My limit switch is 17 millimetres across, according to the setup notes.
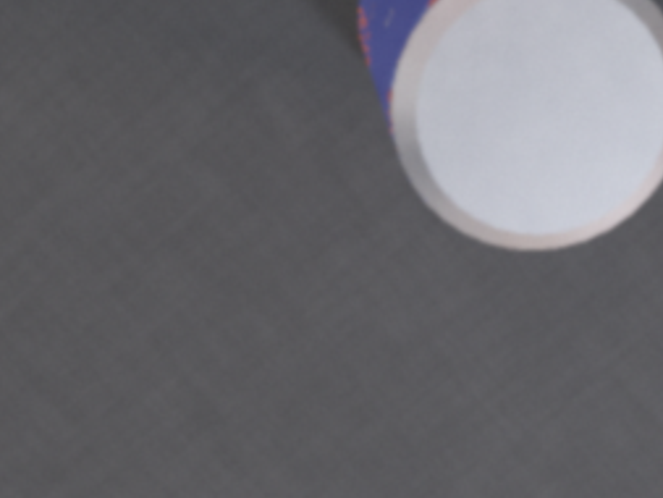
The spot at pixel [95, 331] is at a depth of 403 millimetres.
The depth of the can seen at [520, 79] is 250 millimetres.
